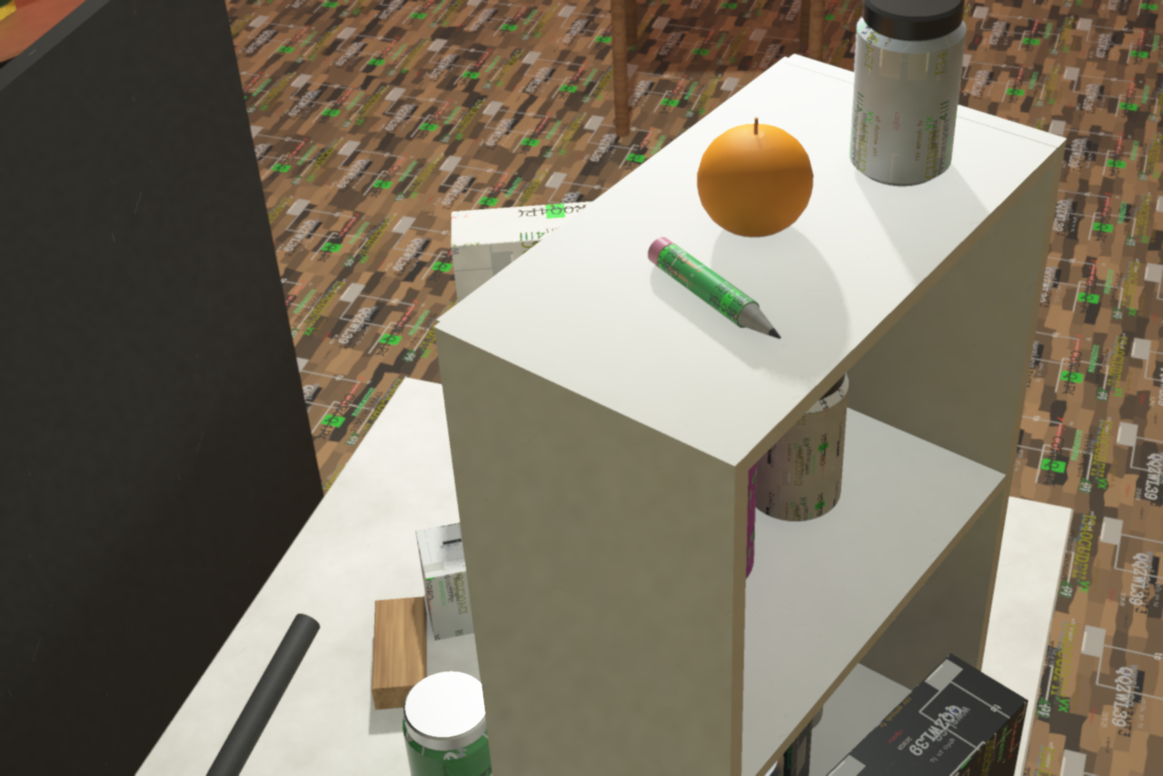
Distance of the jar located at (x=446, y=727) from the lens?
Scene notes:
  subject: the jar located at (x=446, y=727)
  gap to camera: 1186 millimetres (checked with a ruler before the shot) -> 1186 millimetres
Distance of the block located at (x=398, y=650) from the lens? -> about 1411 millimetres
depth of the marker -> about 888 millimetres
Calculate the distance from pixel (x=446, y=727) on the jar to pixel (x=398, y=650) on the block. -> about 234 millimetres
